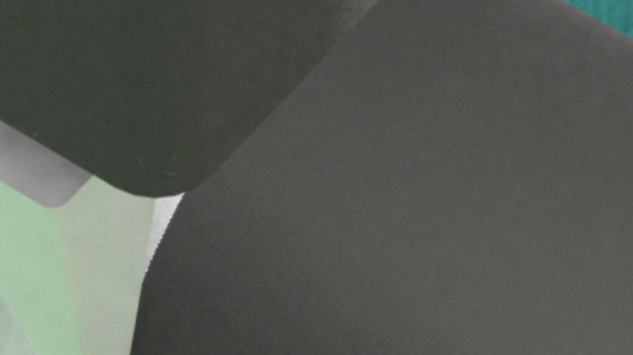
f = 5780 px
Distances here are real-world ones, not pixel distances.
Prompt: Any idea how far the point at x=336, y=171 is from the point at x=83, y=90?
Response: 8.3 centimeters

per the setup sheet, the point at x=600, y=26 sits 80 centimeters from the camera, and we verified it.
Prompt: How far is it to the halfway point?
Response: 40 centimeters

